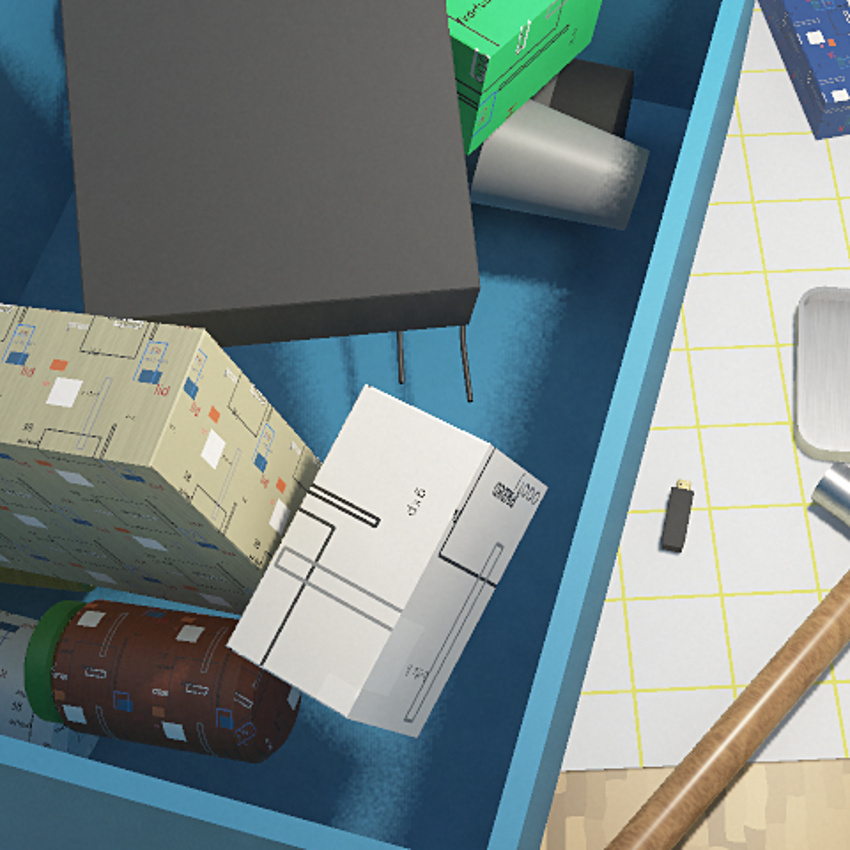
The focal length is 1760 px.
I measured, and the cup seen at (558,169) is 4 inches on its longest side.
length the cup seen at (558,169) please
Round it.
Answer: 4 inches
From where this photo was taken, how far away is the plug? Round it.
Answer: 44 inches
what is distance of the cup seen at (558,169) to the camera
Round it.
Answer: 44 inches
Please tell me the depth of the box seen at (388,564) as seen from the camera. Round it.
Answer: 33 inches
